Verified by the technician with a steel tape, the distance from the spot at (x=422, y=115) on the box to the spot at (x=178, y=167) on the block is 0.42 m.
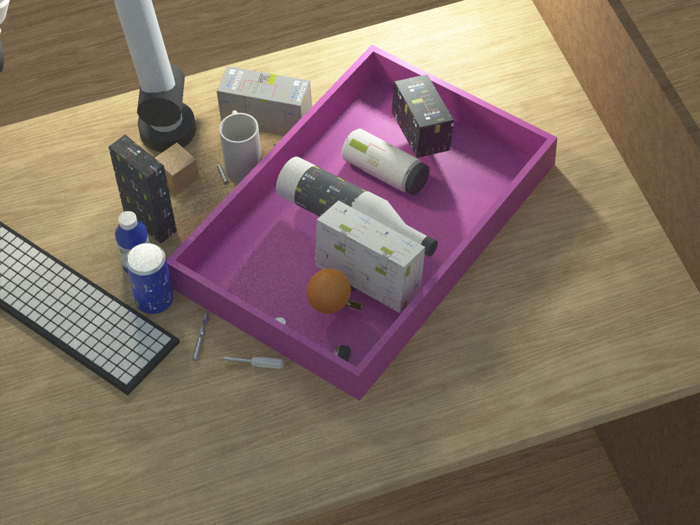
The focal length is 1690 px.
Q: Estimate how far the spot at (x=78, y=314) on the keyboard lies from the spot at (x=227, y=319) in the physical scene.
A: ~0.24 m
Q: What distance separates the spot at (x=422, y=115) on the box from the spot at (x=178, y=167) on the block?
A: 0.42 m
